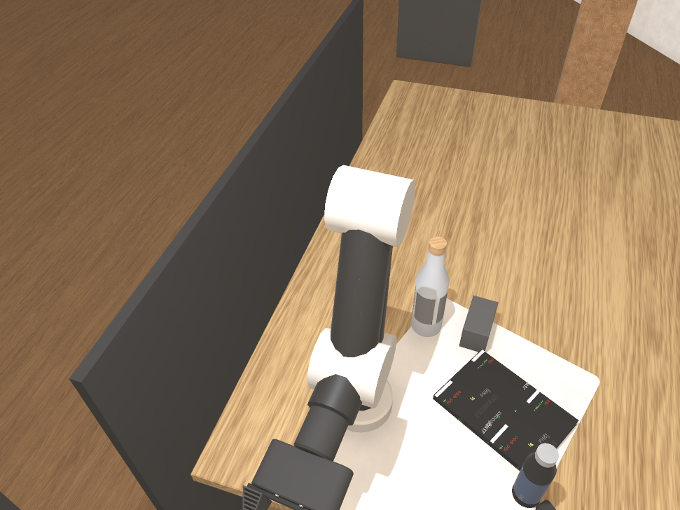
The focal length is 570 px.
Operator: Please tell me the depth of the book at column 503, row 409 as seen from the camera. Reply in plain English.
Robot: Looks like 998 millimetres.
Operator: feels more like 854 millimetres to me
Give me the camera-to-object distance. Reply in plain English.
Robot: That's 998 millimetres.
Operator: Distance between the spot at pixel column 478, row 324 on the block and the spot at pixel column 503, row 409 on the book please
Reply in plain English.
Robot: I'd say 161 millimetres.
